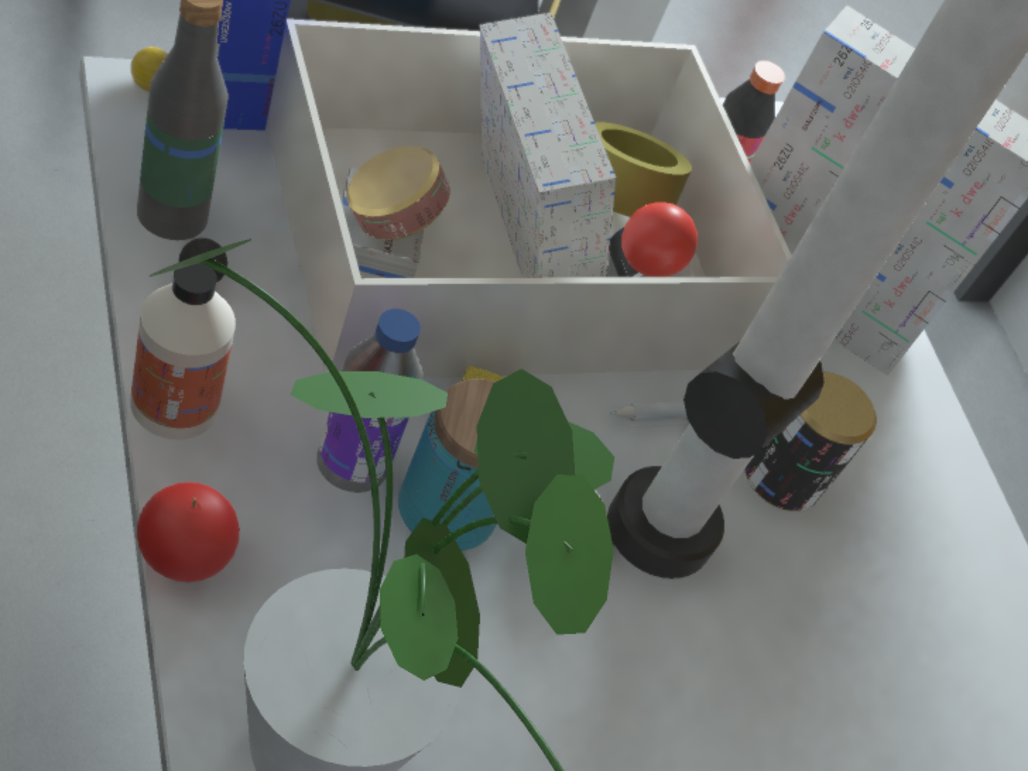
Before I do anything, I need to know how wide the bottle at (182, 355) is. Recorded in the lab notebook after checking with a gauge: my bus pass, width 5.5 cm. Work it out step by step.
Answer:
Depth ~ 105.0 cm
Edges: (138, 344), (229, 356)
Size in pixels = sqrt((229 - 138)**2 + (356 - 344)**2) = 92 px
Focal length ~ 1450 px
Actual size = depth * size in pixels / focal length = 105.0 * 92 / 1450 = 6.7 cm
